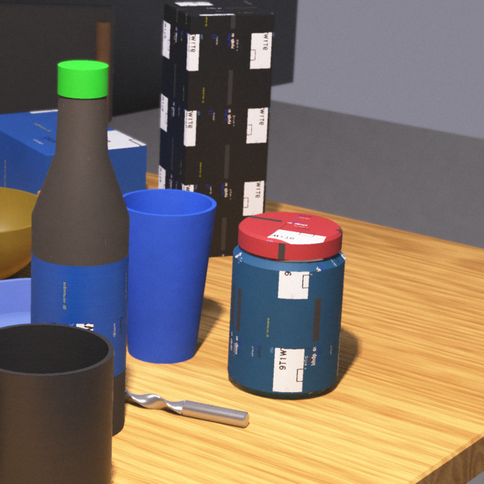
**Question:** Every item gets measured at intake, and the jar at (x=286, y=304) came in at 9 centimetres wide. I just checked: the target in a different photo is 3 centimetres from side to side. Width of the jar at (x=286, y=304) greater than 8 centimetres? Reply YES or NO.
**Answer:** YES

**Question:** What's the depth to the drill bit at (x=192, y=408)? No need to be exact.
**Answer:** 126 centimetres

